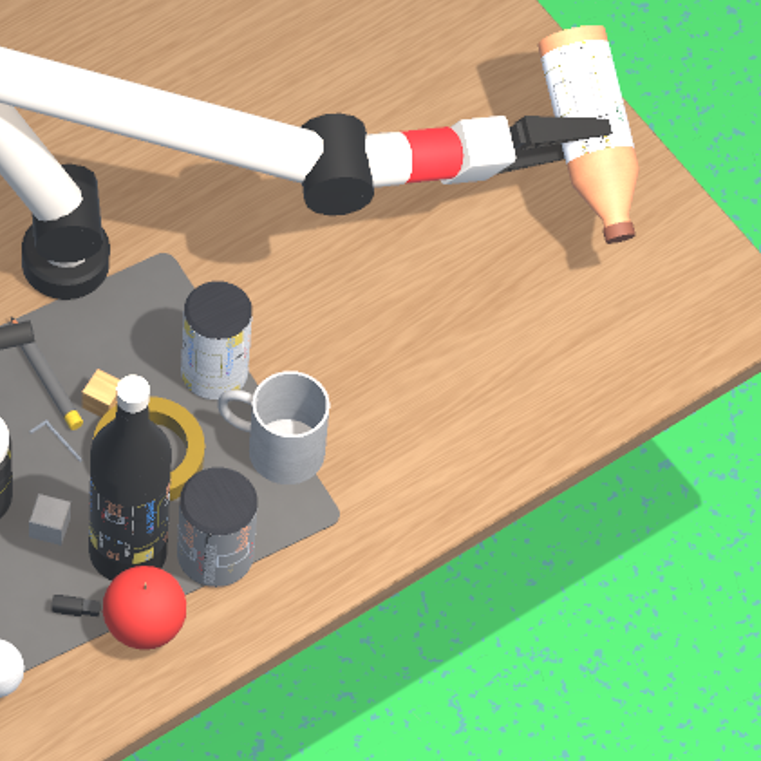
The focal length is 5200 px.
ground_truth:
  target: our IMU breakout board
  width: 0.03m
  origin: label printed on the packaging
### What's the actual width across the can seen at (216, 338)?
approx. 0.06m

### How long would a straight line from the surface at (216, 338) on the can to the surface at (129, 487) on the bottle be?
approx. 0.23m

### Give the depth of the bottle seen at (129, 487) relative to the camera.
approx. 4.84m

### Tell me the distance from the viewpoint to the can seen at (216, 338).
approx. 5.01m

